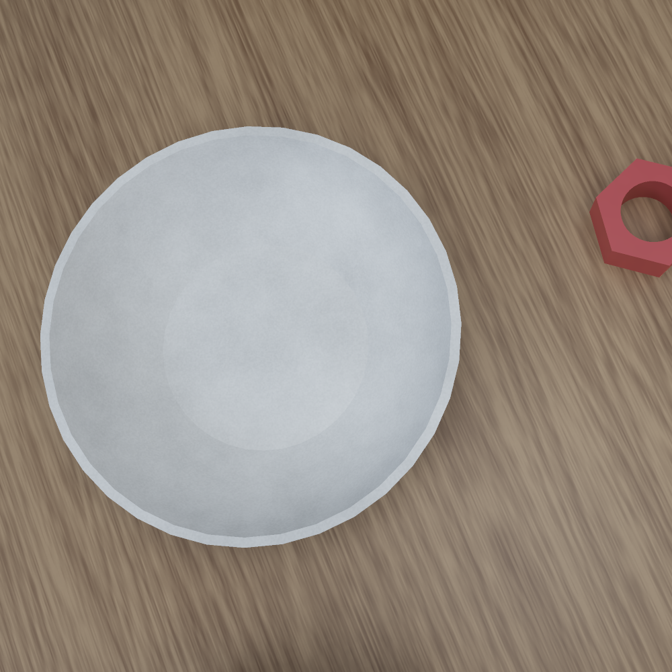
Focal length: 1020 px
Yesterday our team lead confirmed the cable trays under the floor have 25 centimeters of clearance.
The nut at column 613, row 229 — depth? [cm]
roughly 33 cm
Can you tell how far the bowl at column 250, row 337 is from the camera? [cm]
roughly 35 cm
